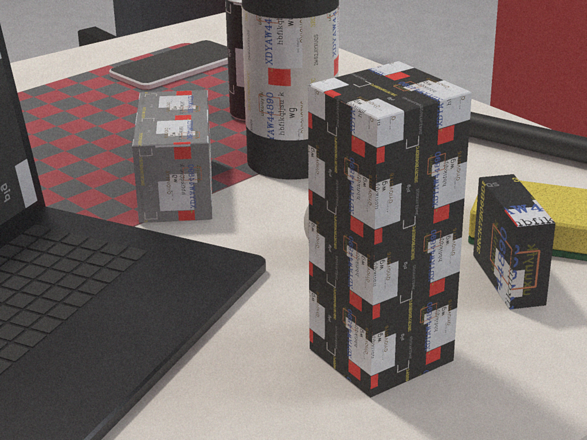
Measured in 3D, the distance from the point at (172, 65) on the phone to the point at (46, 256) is 0.464 m.
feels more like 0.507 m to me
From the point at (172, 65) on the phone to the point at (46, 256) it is 0.464 m.
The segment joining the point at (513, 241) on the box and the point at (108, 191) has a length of 0.393 m.
